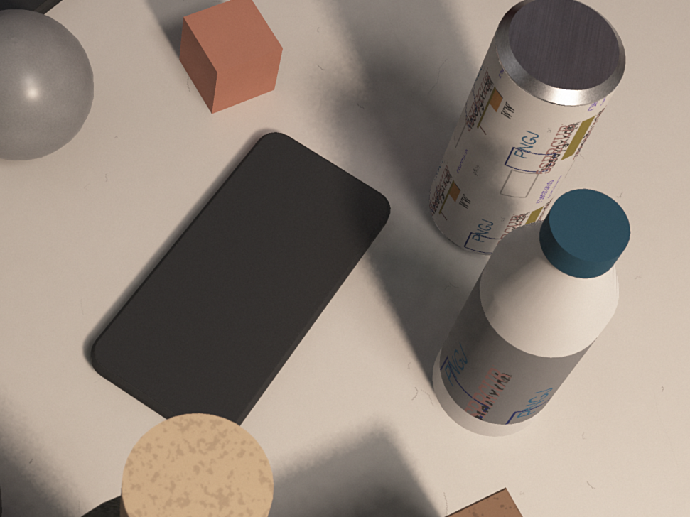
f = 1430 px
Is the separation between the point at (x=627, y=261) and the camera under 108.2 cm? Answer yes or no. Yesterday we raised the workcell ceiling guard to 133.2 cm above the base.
Yes
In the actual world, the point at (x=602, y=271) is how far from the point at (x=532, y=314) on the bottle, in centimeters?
3.4
